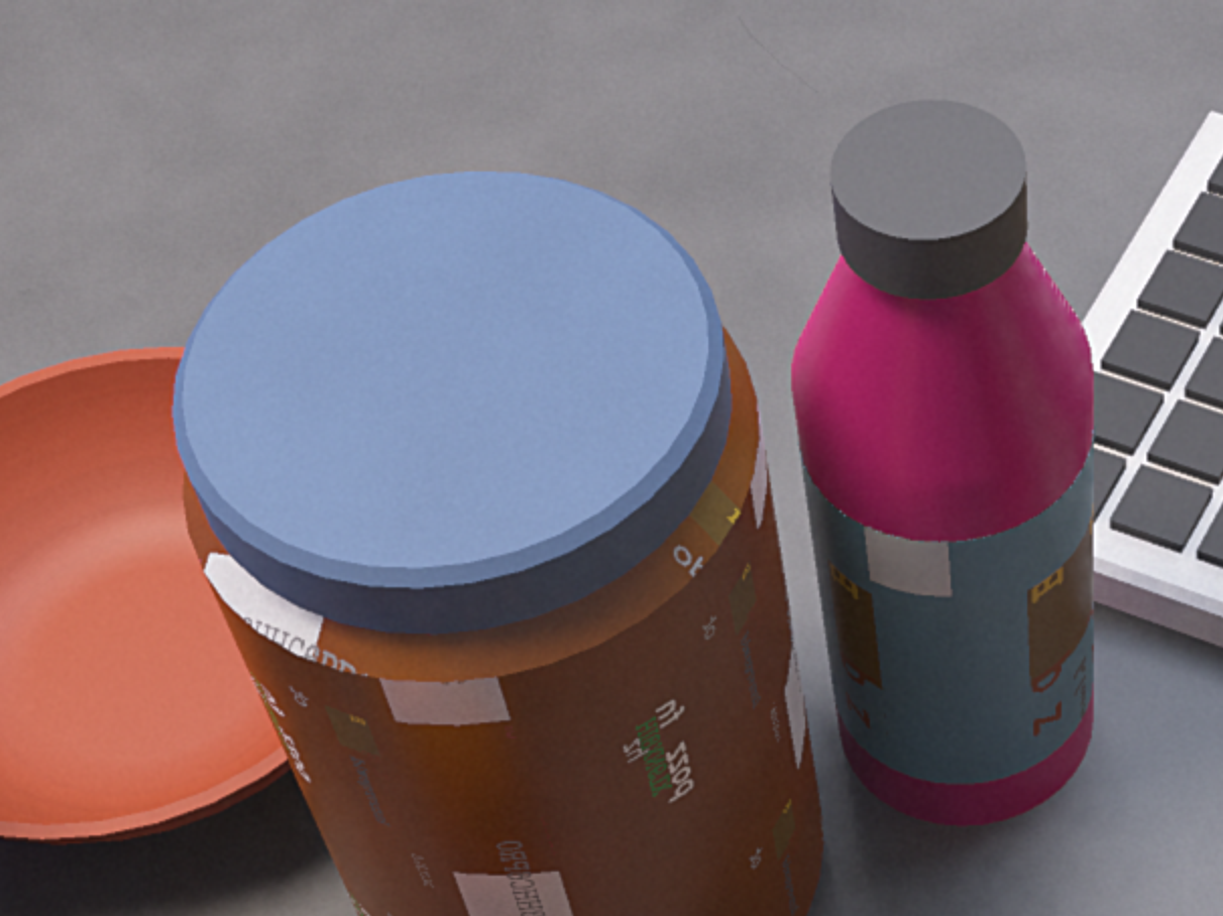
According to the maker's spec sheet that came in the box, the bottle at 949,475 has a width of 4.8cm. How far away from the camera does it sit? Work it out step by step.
Physical span = 4.8 cm, as given
Endpoints: (802, 462), (1092, 462)
Apparent span = 1092 - 802 = 290 px
Focal length ≈ 2690 px
Distance = focal length * physical span / apparent span = 2690 * 4.8 / 290 = 44.5 cm
